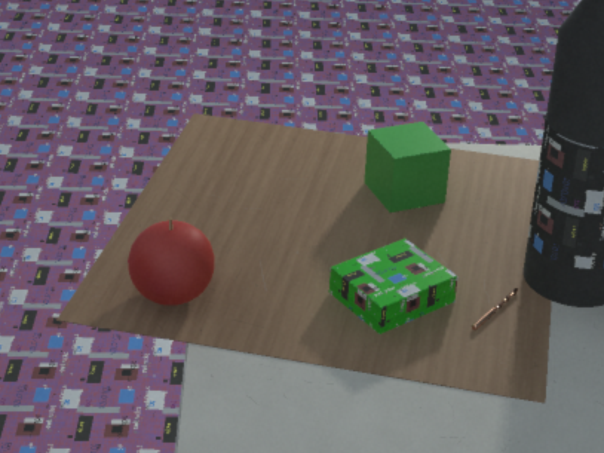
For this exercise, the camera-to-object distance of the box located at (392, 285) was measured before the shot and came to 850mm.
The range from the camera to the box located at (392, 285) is 850mm.
